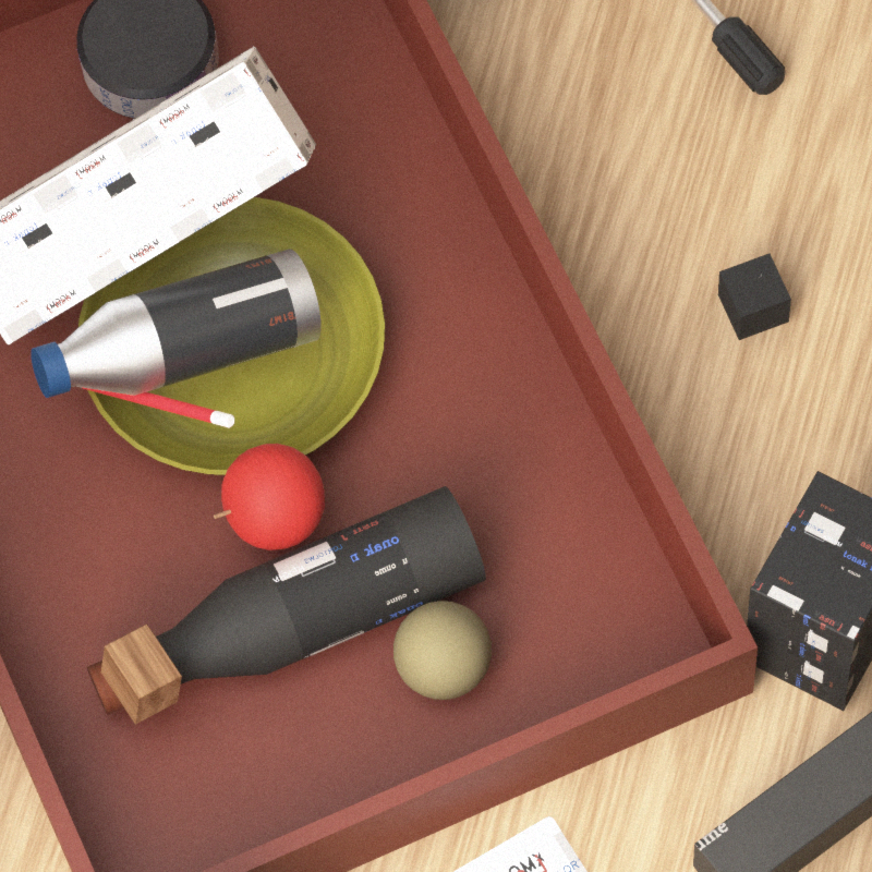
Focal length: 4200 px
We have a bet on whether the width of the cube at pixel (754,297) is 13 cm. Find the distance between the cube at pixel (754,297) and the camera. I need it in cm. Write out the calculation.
True span ≈ 3.8 cm
Edges: (724, 307), (784, 285)
Apparent span = √((784 - 724)² + (307 - 285)²) = 64 px
Depth = focal length × true span / apparent span = 4200 × 3.8 / 64 = 249.4 cm
